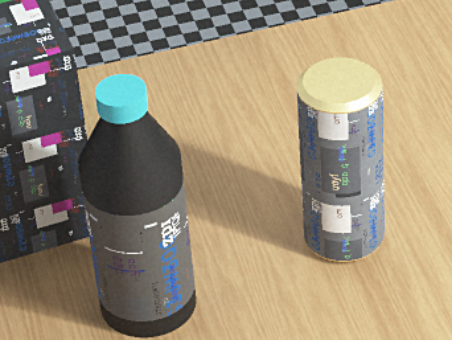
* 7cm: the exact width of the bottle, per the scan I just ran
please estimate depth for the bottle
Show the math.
True span ≈ 7.0 cm, as given
Endpoints: (86, 211), (186, 199)
Apparent span = √((186 − 86)² + (211 − 199)²) = 101 px
Focal length ≈ 1910 px
Depth = focal length × true span ÷ apparent span = 1910 × 7.0 ÷ 101 = 132.4 cm
